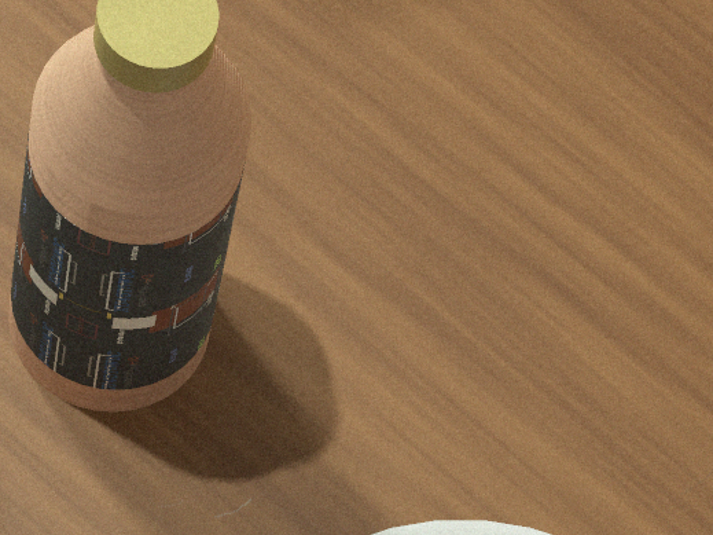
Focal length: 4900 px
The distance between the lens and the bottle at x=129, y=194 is 48 in.
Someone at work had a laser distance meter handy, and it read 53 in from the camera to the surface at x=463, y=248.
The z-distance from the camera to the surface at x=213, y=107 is 47 in.
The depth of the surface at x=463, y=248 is 53 in.
